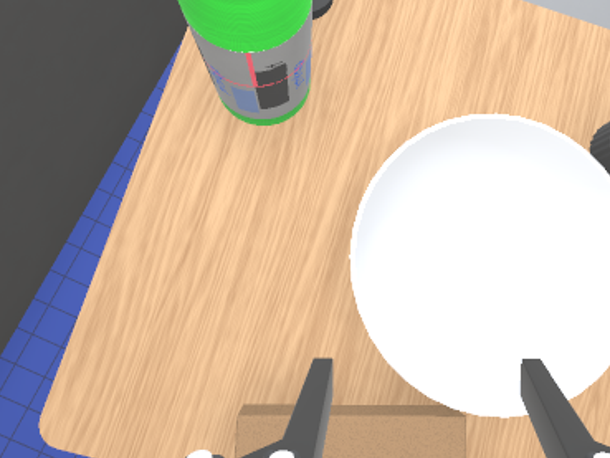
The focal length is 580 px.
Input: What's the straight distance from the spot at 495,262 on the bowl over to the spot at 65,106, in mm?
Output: 678
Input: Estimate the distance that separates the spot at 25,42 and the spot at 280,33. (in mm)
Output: 543
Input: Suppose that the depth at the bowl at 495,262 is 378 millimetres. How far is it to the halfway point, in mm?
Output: 189
